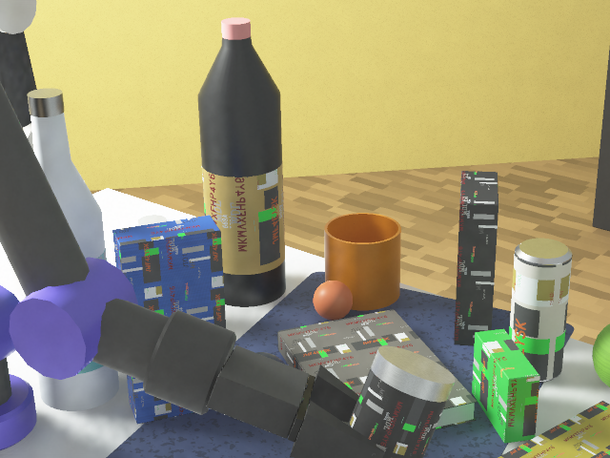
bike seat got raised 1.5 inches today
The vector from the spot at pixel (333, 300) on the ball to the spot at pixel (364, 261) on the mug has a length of 2.2 inches.
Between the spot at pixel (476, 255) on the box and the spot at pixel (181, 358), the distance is 15.3 inches.
